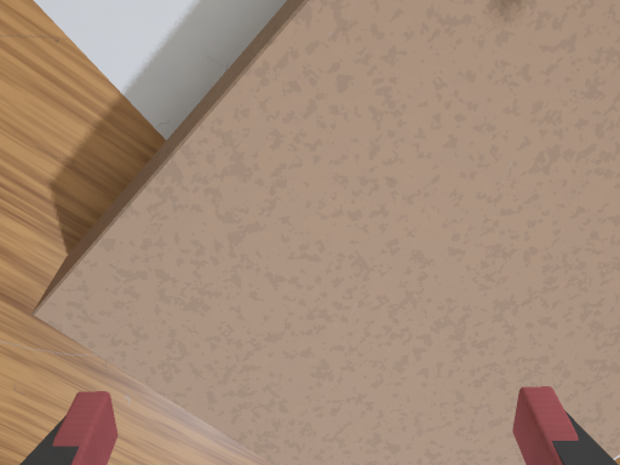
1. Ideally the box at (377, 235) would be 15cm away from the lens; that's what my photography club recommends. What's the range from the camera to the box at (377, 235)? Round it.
18cm
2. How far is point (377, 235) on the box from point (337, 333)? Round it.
4cm
